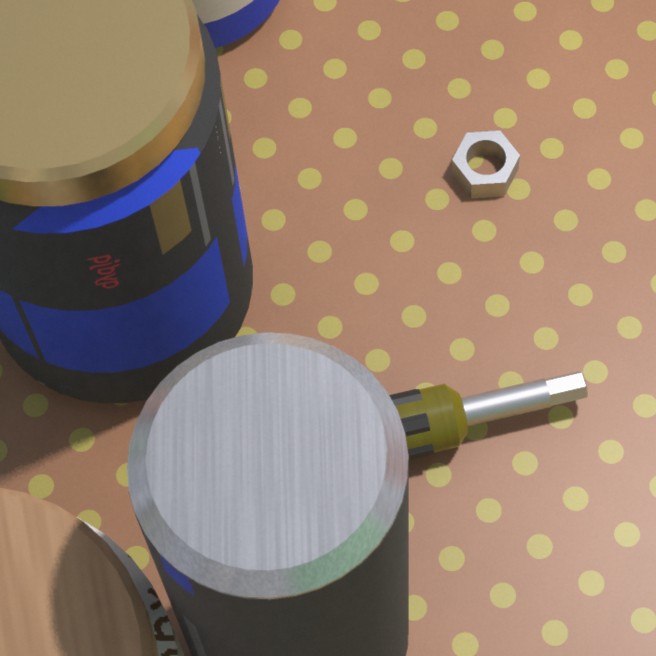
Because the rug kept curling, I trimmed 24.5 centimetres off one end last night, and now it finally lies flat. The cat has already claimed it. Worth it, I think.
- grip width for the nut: 1.8 centimetres
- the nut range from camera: 54.4 centimetres
